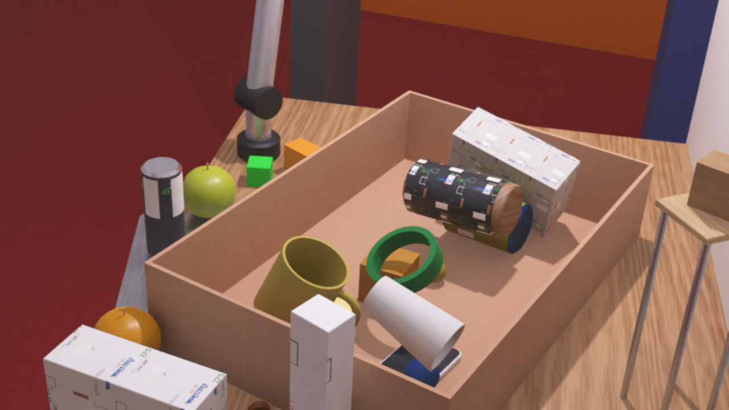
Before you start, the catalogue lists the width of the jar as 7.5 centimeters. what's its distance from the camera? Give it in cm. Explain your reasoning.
Actual size ≈ 7.5 cm (from the question)
Edges: (455, 224), (469, 170)
Size in the image = √((469 − 455)² + (224 − 170)²) = 56 px
Focal length ≈ 1030 px
Distance = focal length × actual size ÷ size in the image = 1030 × 7.5 ÷ 56 = 137.9 cm
